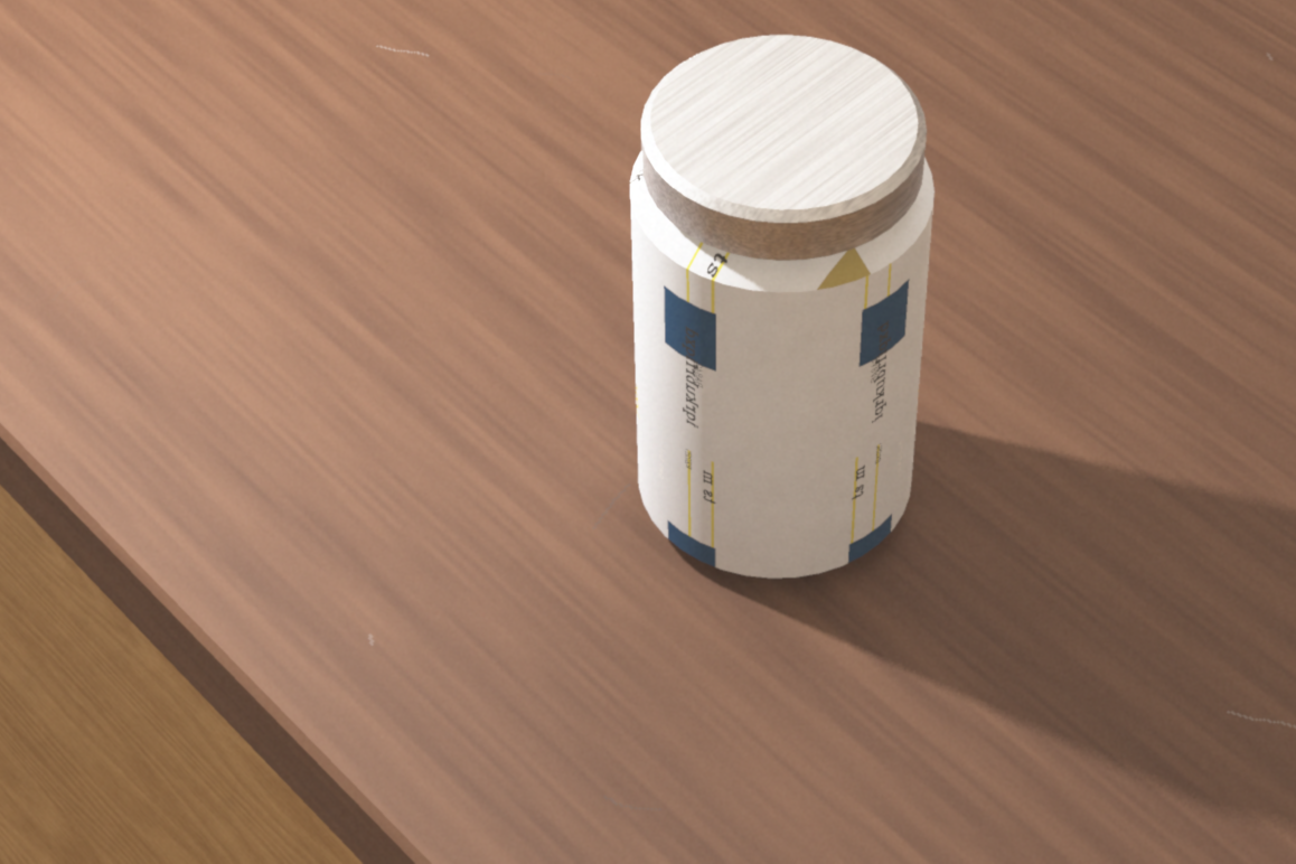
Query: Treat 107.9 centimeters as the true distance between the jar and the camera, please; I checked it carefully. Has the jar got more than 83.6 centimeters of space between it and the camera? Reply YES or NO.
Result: YES
